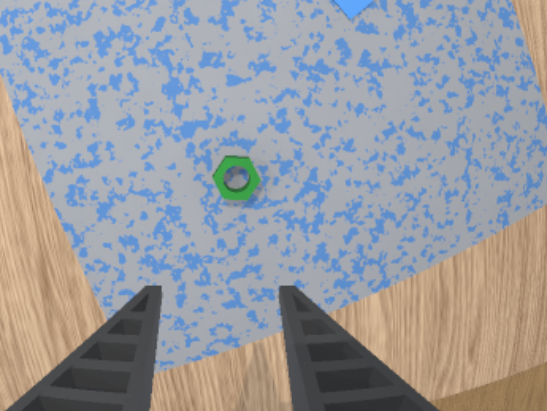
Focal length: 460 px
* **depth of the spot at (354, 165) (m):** 0.37
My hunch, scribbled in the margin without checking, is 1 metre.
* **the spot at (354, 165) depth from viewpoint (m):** 0.37
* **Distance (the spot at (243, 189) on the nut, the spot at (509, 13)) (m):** 0.29
